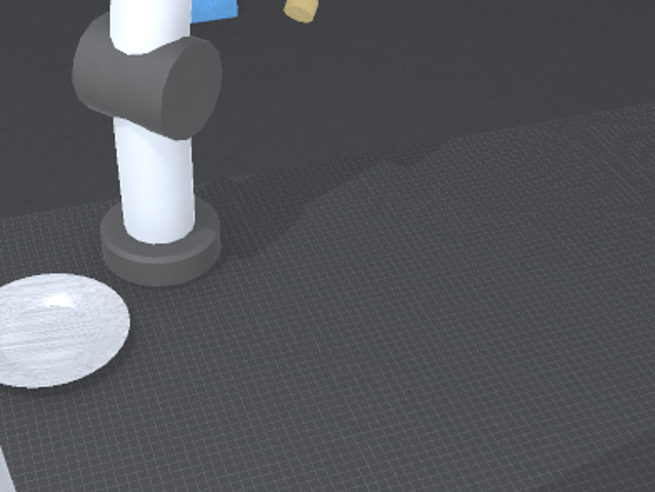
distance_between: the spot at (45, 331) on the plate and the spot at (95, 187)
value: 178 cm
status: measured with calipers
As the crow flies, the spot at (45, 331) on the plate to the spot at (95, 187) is 178 cm.
